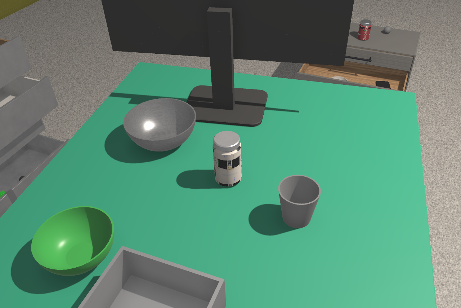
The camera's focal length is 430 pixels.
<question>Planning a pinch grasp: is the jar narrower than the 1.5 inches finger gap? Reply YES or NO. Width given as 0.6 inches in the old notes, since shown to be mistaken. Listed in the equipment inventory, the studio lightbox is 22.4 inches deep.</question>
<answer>NO</answer>
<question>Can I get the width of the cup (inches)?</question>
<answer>That'd be about 3.1 inches.</answer>
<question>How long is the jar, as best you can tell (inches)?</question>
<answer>Approximately 4.8 inches.</answer>
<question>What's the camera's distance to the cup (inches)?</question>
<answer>Around 34.1 inches.</answer>
